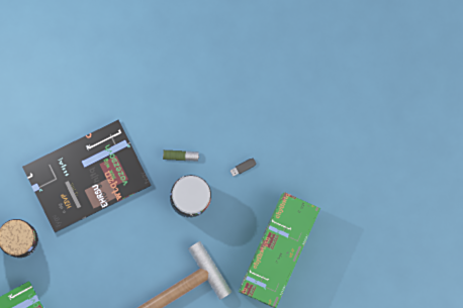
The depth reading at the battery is 294cm.
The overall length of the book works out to 19cm.
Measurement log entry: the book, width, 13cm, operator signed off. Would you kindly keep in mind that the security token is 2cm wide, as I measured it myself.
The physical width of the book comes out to 13cm.
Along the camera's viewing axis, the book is 286cm out.
